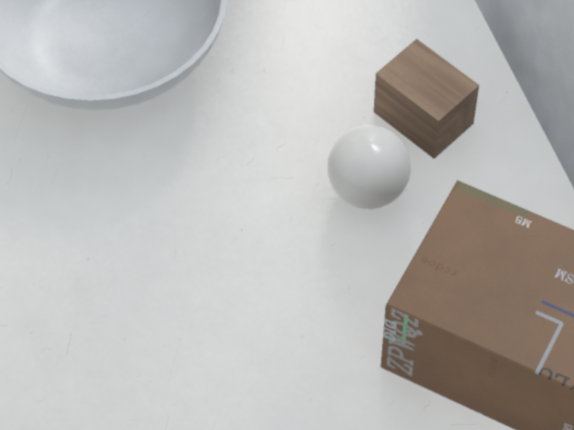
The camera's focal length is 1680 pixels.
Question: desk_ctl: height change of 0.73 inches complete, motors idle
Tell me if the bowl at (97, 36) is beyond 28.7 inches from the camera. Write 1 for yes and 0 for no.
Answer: 1

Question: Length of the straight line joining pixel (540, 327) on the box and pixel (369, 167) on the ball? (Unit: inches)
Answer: 5.1 inches.

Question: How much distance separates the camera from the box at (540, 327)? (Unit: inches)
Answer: 29.9 inches.

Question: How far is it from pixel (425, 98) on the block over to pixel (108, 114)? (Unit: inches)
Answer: 6.7 inches.

